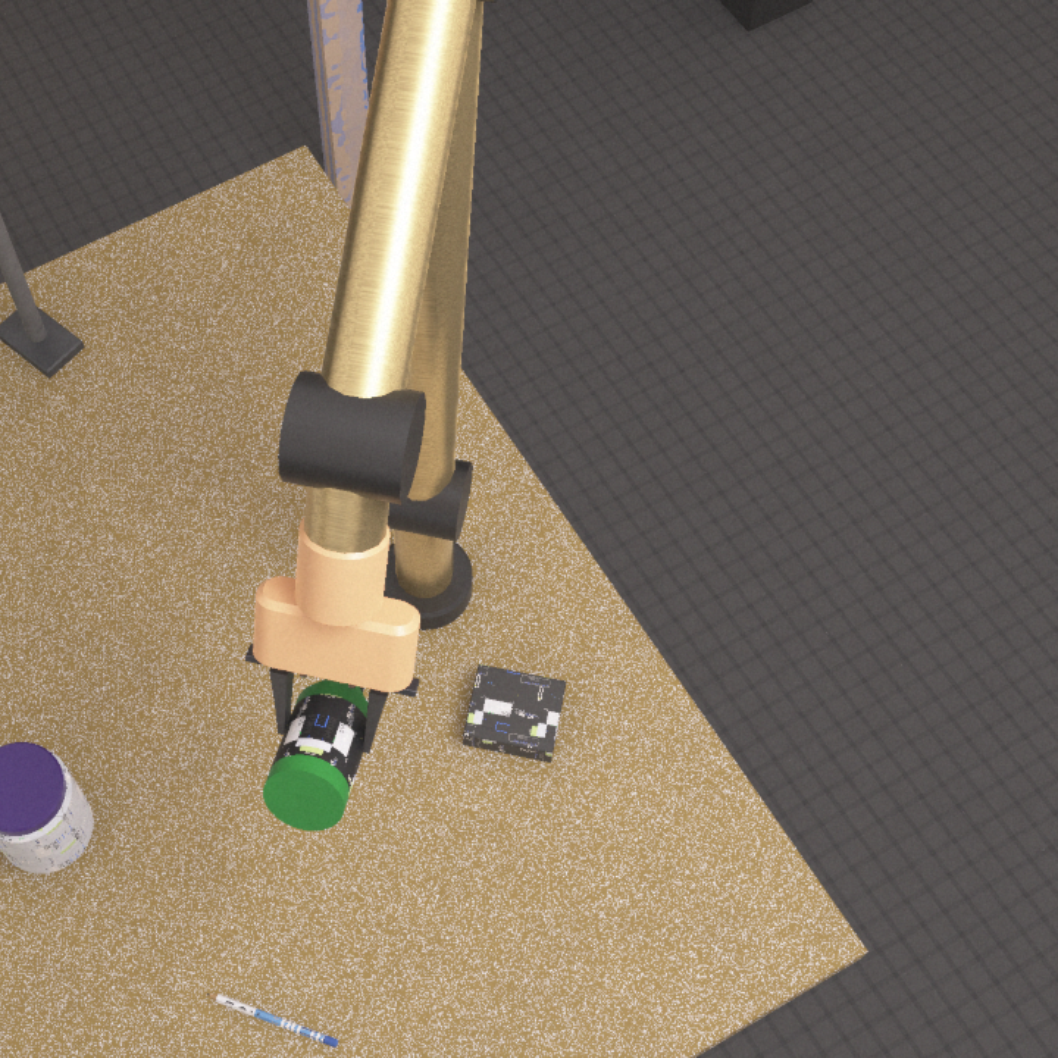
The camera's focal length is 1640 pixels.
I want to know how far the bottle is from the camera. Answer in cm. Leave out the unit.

110.2

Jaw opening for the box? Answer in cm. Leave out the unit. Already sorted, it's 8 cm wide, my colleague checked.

8

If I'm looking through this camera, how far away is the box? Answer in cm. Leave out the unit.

149.4

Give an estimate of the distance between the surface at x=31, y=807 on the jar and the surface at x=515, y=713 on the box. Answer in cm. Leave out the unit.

44

